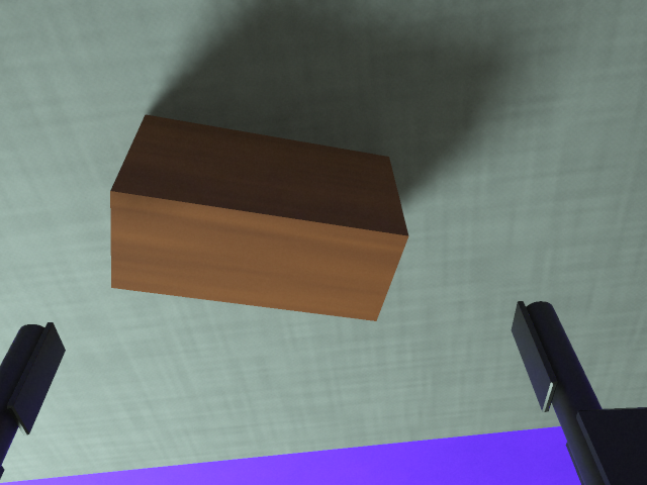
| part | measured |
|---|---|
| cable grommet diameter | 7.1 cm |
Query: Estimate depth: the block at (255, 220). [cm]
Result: 14.7 cm
